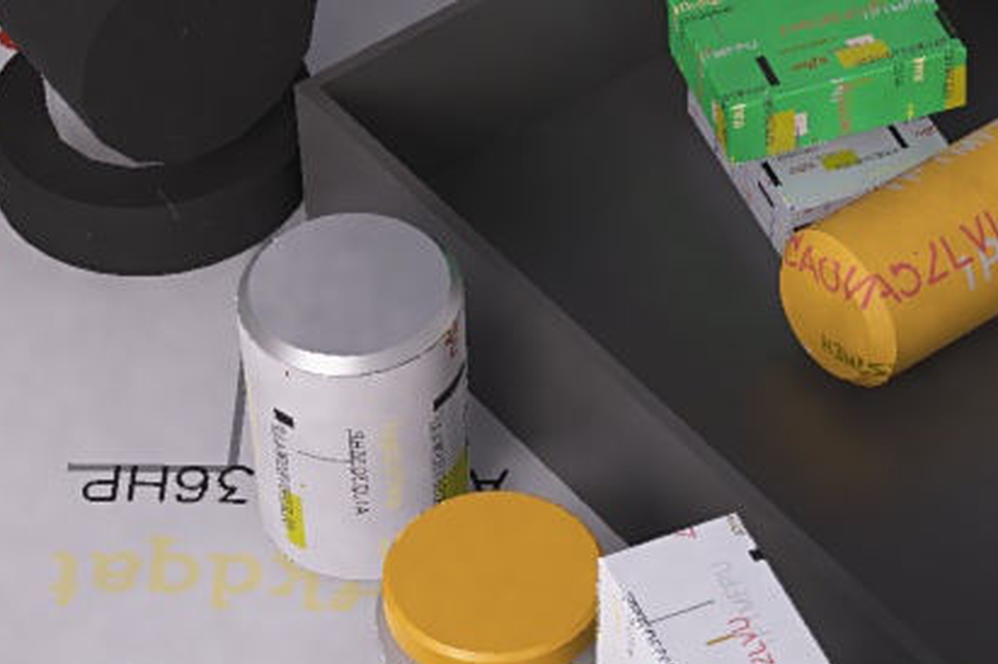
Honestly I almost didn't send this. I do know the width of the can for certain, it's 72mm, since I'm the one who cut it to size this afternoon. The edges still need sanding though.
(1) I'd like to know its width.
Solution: 72mm
